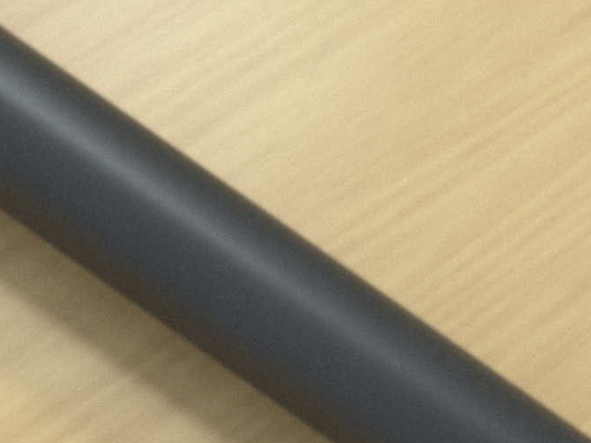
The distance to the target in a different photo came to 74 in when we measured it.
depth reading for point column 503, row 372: 13 in.
